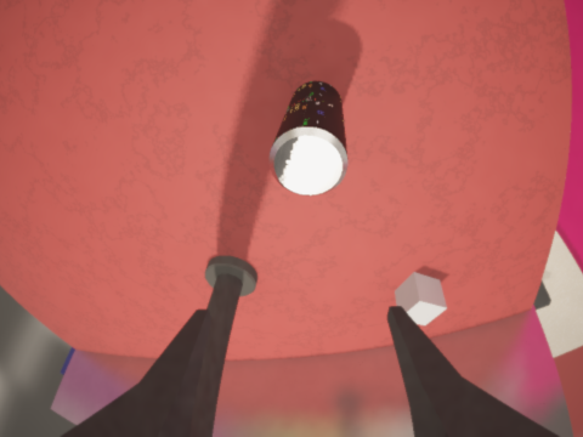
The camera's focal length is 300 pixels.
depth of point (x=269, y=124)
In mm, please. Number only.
315

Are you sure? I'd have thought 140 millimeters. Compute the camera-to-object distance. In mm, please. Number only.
315

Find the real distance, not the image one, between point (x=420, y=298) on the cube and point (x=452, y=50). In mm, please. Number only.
339

